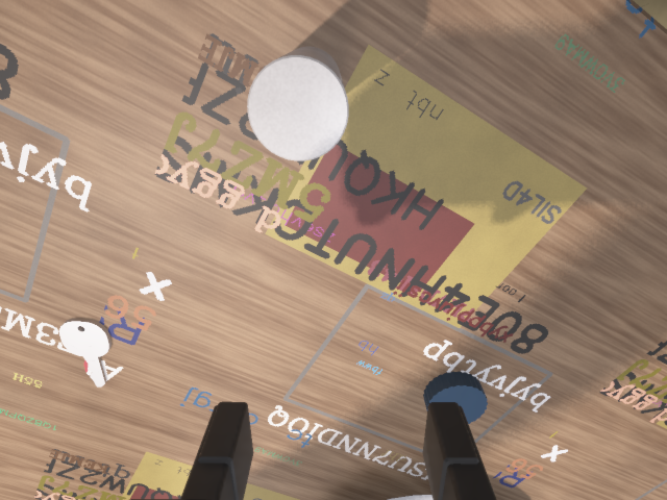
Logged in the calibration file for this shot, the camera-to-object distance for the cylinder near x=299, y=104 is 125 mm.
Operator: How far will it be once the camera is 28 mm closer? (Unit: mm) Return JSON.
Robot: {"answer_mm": 97}
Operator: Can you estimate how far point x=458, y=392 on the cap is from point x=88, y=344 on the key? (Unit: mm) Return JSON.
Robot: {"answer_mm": 266}
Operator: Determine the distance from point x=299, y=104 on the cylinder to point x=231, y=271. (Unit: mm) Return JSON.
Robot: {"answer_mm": 156}
